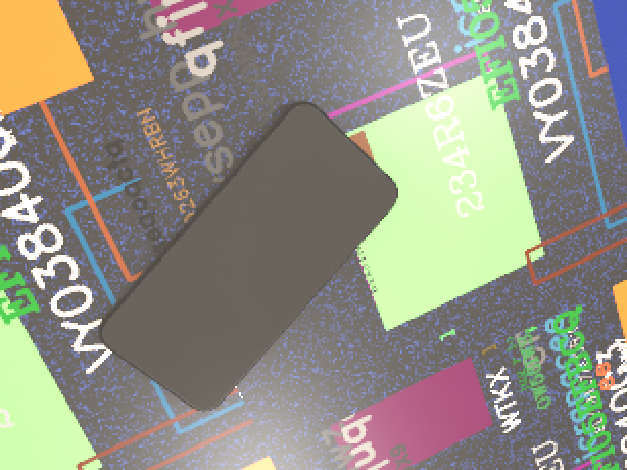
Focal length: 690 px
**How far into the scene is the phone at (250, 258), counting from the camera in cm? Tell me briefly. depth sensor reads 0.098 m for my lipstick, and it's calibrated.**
It's roughly 32.5 cm from the lens.

